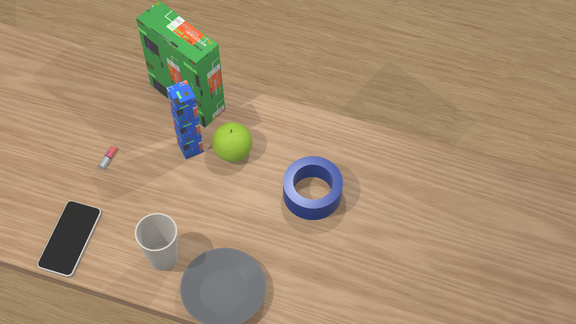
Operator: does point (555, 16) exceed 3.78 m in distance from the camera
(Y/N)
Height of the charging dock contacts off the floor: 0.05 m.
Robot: N
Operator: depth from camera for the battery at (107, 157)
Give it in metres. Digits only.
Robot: 1.79
